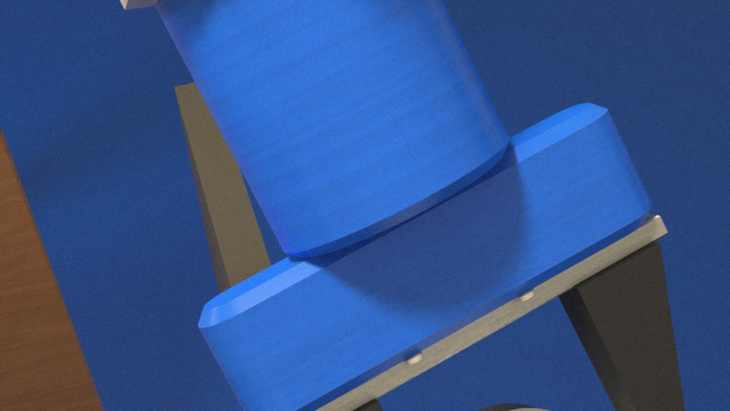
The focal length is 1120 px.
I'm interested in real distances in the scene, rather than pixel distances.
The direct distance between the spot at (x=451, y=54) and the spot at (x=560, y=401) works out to 1502 millimetres.
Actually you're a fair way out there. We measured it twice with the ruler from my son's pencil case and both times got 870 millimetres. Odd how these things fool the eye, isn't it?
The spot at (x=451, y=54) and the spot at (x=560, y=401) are 870 millimetres apart.
